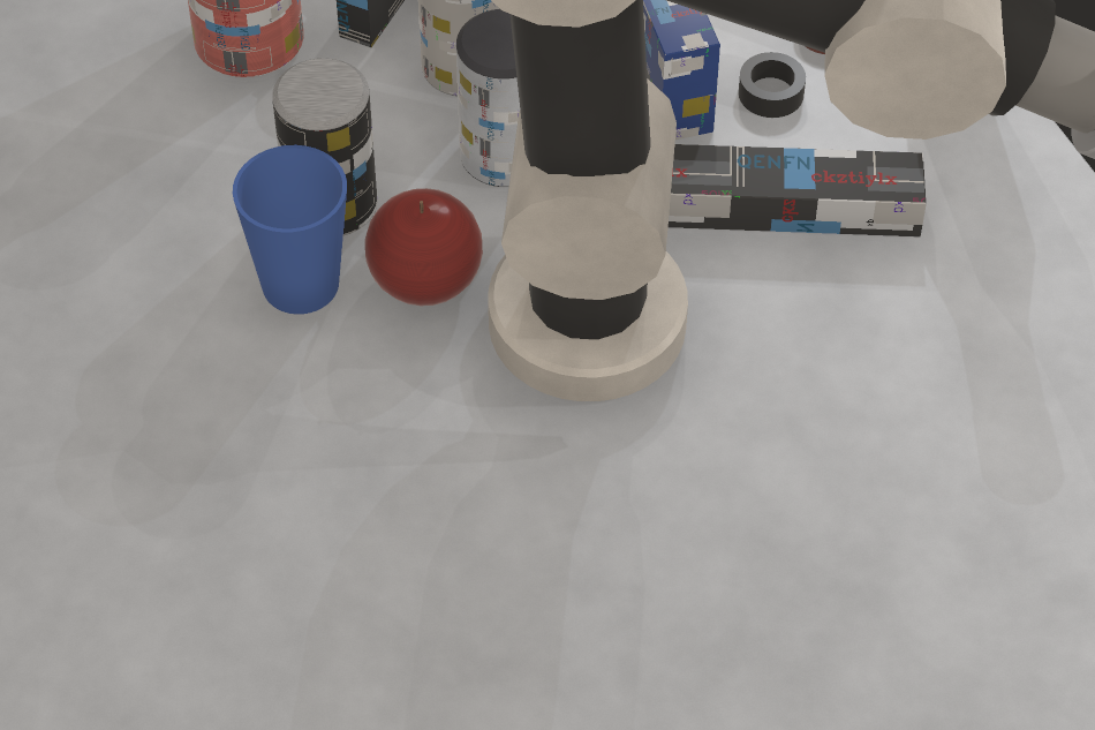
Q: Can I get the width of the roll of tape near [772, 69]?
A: About 0.05 meters.
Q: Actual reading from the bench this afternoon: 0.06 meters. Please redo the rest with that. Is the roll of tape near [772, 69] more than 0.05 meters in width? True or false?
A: True.
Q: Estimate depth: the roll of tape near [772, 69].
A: About 2.41 meters.
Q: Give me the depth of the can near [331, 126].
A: About 2.2 meters.
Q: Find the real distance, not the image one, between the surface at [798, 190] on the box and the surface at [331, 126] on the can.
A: About 0.42 meters.
